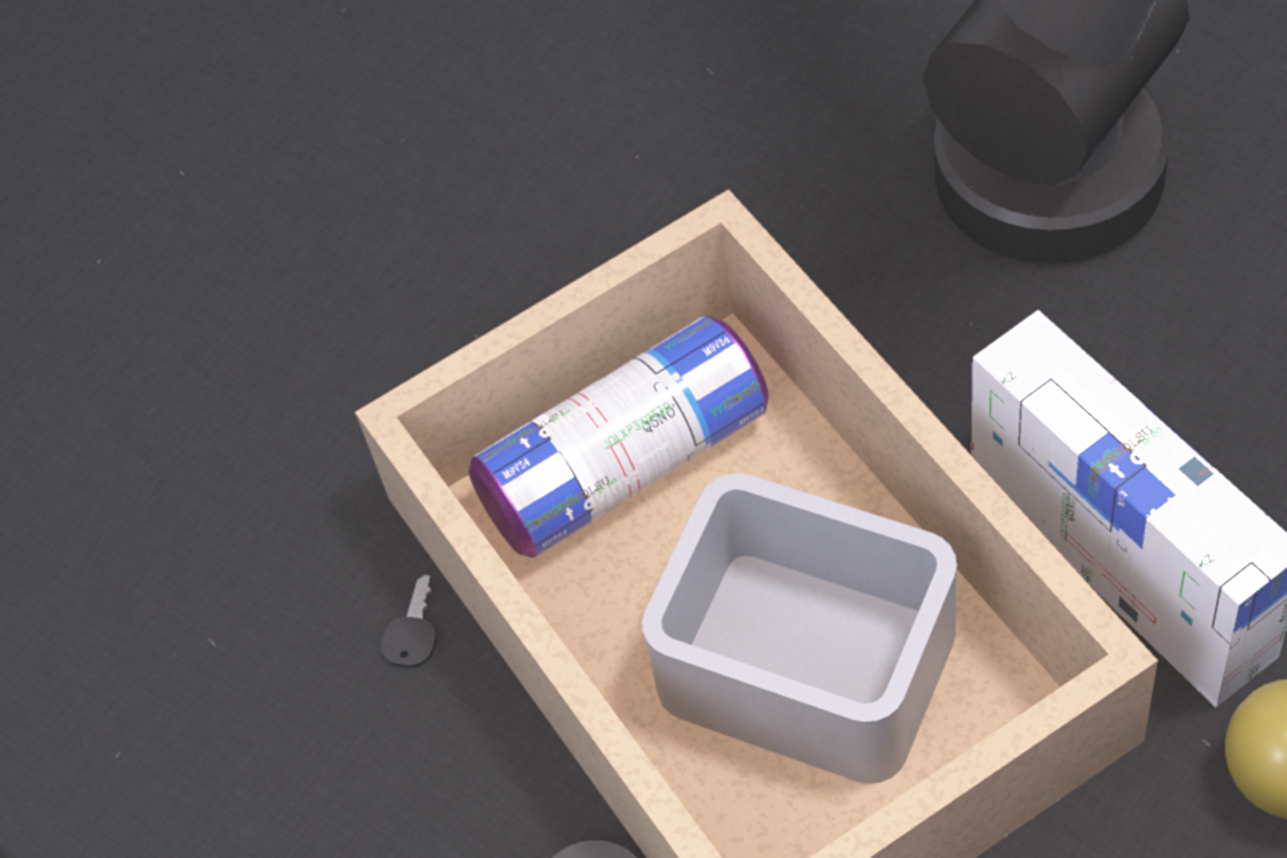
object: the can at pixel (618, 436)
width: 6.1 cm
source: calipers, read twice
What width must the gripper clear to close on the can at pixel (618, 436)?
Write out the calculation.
Actual size = 6.1 cm (your figure)
No estimate is needed, so the answer is 6.1 cm.
